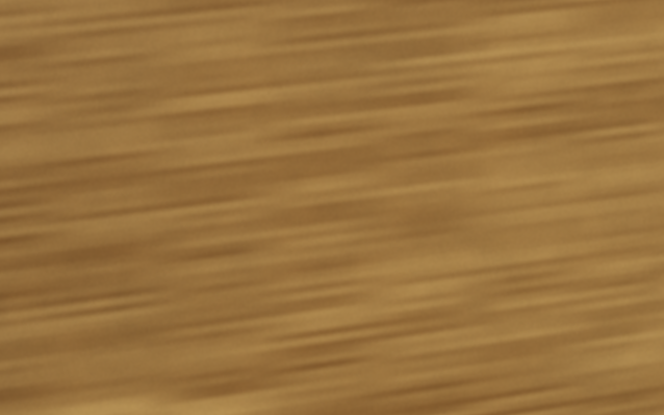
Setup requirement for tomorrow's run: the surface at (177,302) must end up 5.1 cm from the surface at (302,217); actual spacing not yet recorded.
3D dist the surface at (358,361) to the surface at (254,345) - 3.1 cm
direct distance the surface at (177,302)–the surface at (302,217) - 3.9 cm
